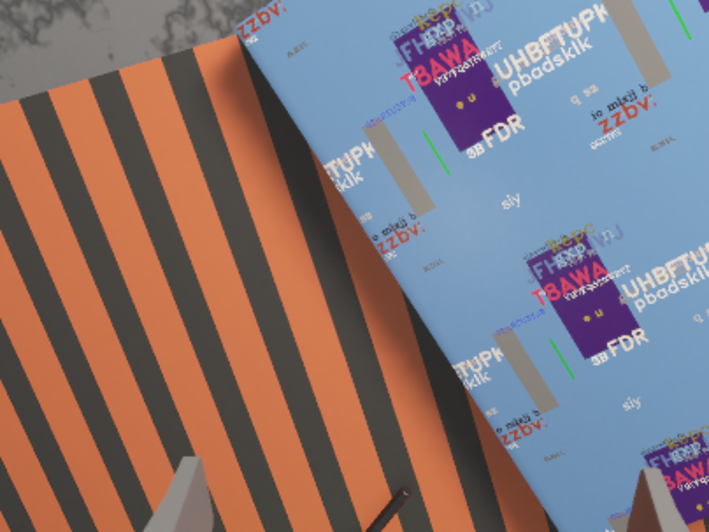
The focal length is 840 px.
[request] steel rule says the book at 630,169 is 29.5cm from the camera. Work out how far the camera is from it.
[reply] 29.5cm
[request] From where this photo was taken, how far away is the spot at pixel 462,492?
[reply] 38.8cm
